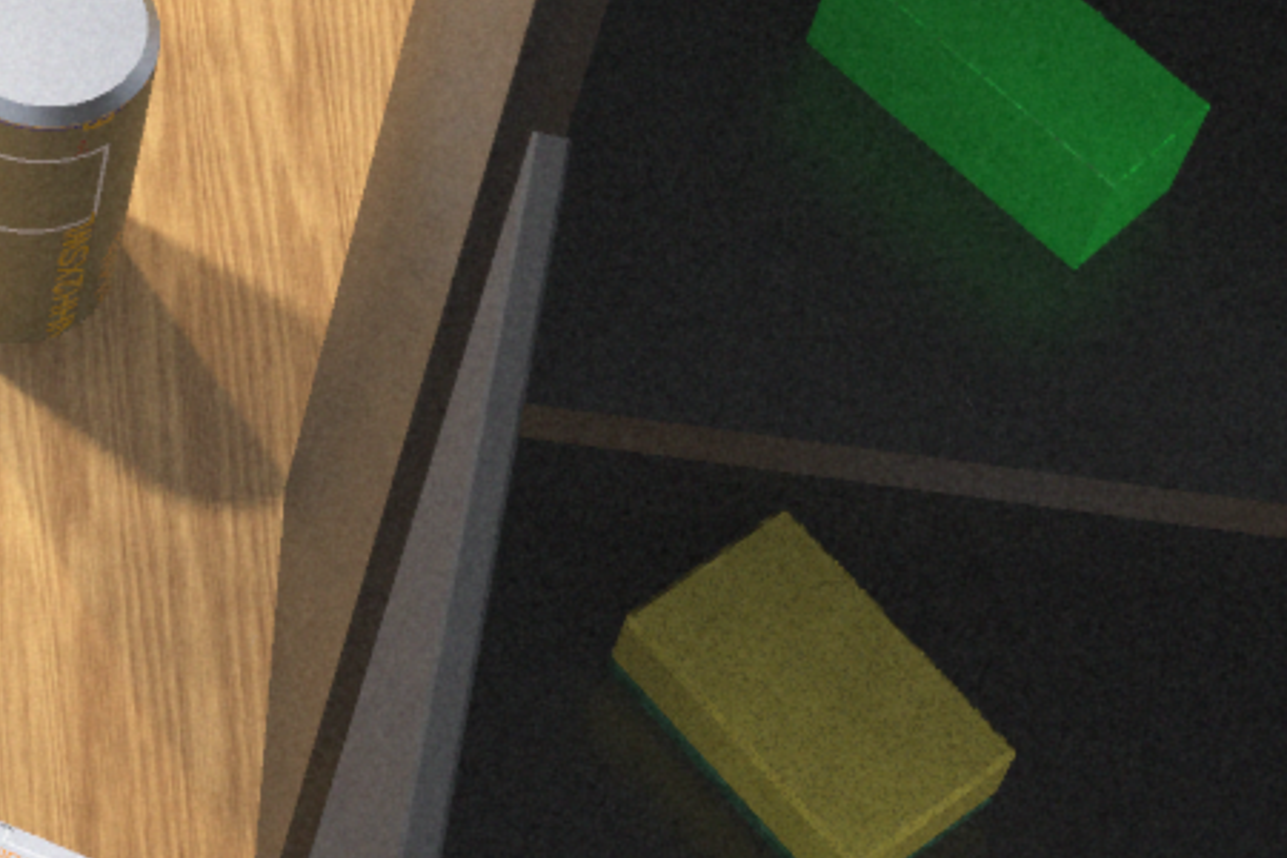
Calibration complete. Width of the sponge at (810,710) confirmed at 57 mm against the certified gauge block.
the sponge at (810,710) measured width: 57 mm
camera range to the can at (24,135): 1221 mm
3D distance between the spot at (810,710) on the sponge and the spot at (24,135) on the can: 224 mm
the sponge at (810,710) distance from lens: 1219 mm
